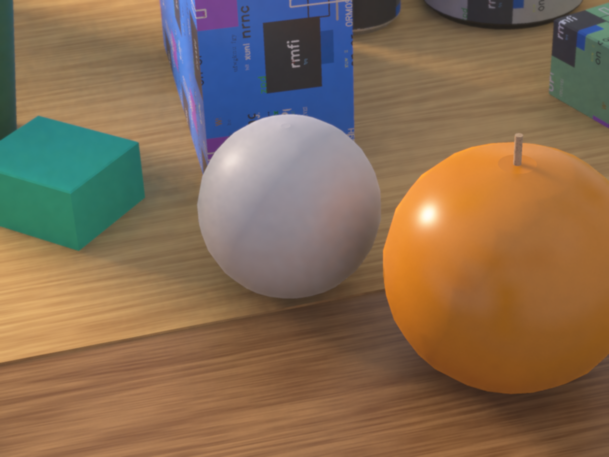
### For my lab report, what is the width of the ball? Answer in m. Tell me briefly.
Roughly 0.064 m.

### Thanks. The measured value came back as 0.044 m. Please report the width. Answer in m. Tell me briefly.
From what you told me, 0.044 m.

